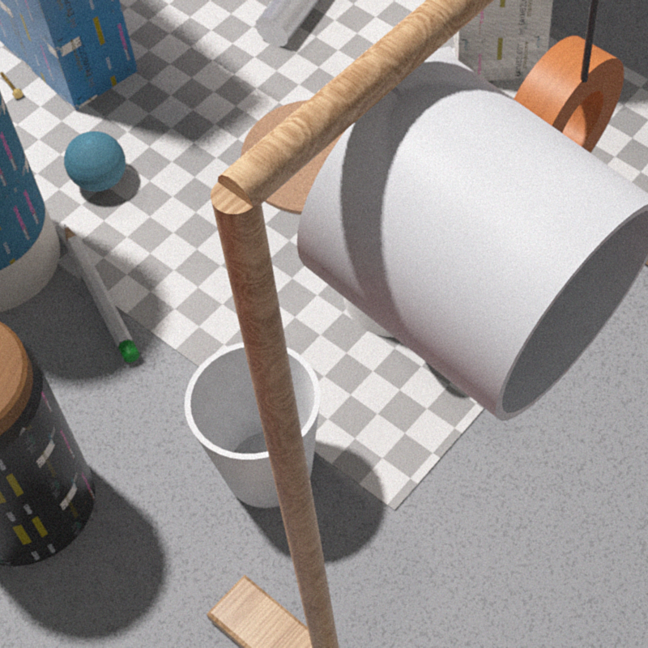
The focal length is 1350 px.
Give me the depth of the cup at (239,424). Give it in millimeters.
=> 792 mm
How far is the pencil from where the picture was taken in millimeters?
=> 852 mm
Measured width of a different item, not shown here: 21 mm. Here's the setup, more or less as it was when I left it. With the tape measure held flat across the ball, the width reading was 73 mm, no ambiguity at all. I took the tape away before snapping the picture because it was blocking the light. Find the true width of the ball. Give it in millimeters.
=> 73 mm
